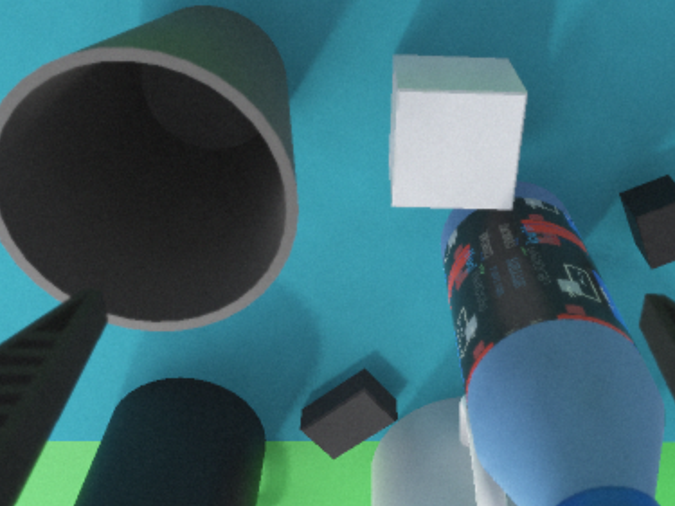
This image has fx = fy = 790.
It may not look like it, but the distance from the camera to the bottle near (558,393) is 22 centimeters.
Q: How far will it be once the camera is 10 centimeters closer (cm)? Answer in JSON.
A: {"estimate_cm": 12}
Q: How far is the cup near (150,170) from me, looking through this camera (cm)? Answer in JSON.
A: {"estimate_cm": 30}
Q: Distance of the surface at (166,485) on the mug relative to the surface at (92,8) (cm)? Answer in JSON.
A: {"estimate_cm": 19.2}
